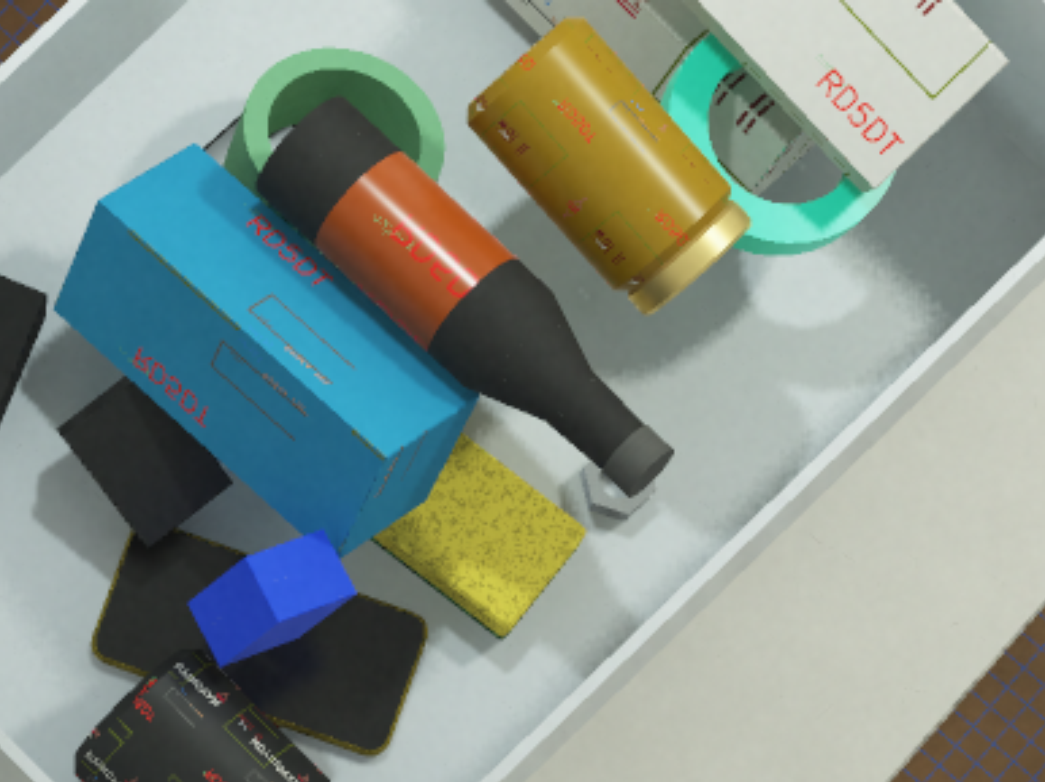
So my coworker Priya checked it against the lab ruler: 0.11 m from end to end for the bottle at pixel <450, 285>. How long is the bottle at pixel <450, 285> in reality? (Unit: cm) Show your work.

True size ≈ 11.0 cm (from the question)
Answer: 11.0 cm
